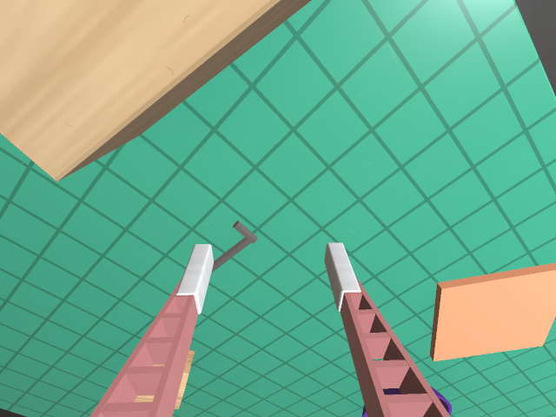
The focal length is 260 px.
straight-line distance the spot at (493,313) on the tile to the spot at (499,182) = 128 millimeters
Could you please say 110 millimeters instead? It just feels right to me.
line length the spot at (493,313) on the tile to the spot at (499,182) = 128 millimeters
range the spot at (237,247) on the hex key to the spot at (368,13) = 157 millimeters
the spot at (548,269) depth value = 208 millimeters
